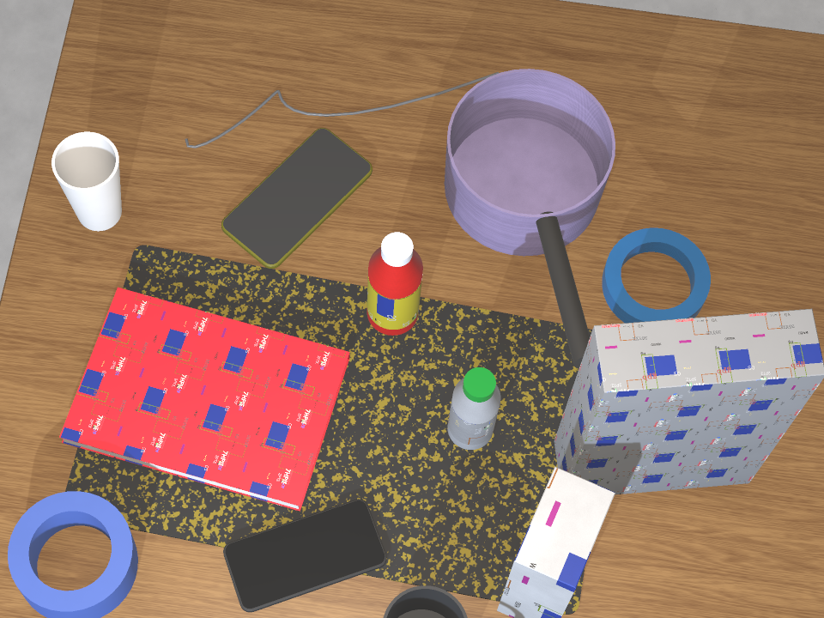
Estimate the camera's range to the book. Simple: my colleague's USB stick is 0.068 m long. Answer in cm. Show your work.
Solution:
Actual span ≈ 24.6 cm
Endpoints: (87, 363), (326, 432)
Span in pixels = sqrt((326 - 87)^2 + (432 - 363)^2) = 249 px
Focal length ≈ 1730 px
Depth = focal length * actual span / span in pixels = 1730 * 24.6 / 249 = 170.9 cm
